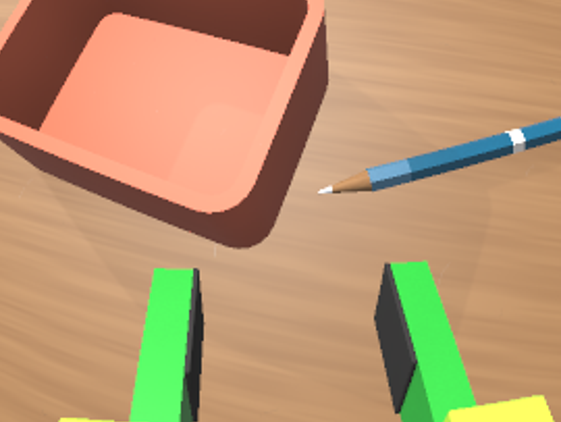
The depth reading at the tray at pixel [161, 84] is 20.5 centimeters.
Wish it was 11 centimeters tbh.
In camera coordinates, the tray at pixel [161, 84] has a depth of 20.5 centimeters.
